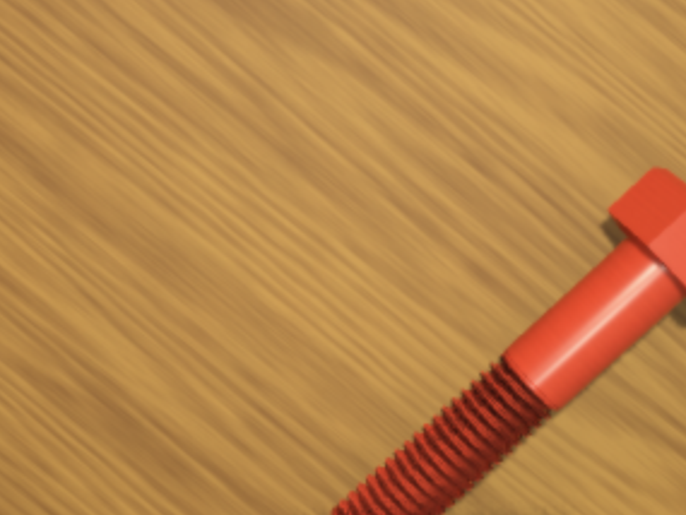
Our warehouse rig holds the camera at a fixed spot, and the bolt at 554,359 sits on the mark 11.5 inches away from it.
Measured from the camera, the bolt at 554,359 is 11.5 inches away.
